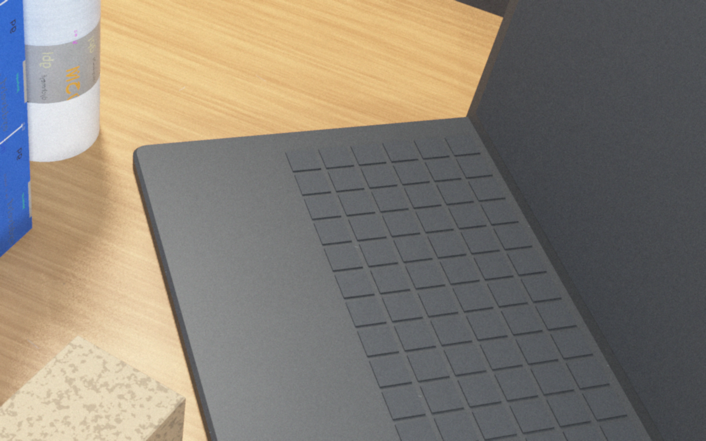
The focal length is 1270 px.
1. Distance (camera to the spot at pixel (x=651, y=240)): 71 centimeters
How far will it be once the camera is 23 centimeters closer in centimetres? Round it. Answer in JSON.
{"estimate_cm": 48}
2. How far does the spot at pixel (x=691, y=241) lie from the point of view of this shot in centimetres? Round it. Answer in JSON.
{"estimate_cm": 68}
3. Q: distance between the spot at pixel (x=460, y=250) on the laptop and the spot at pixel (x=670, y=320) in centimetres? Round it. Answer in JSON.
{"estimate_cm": 16}
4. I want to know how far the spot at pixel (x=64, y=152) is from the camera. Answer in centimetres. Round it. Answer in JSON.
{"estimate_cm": 84}
